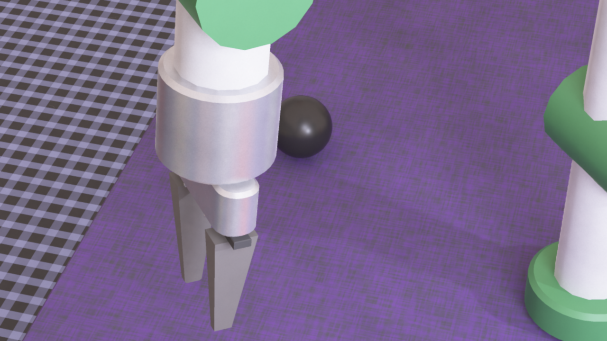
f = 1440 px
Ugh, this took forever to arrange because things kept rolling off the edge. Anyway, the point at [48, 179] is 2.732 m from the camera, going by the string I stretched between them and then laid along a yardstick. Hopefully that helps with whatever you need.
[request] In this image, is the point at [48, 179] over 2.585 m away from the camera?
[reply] Yes.
